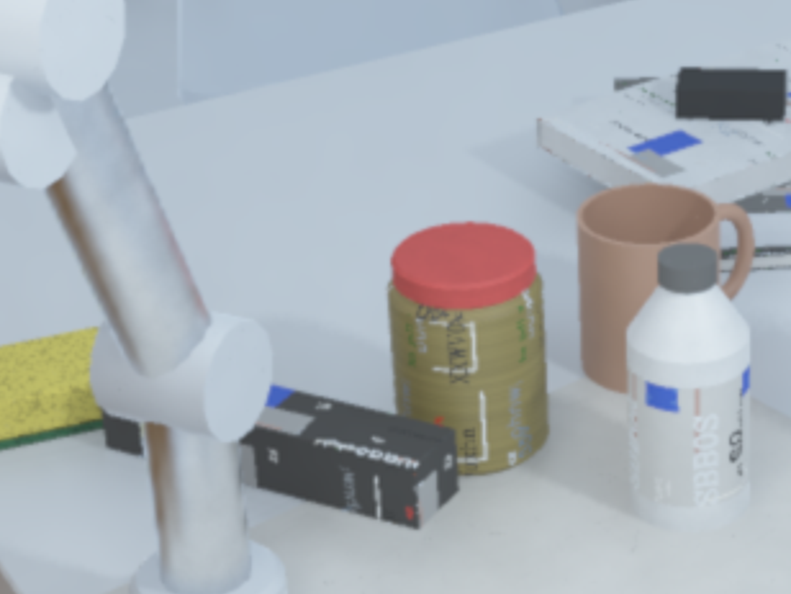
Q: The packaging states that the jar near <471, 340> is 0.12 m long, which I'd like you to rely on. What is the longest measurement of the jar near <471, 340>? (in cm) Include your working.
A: True size ~ 12.0 cm (your figure)
There's nothing to calculate: the length is 12.0 cm.
